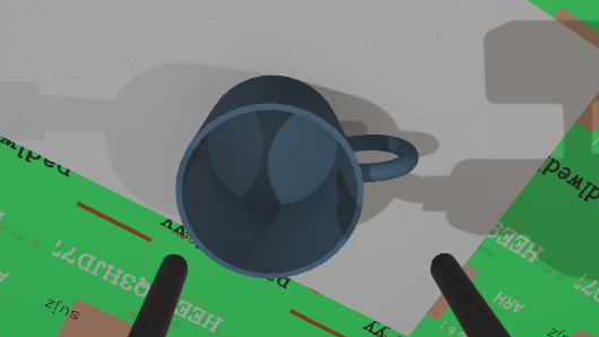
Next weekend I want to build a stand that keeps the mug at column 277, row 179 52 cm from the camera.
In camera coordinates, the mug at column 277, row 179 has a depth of 32.7 cm.
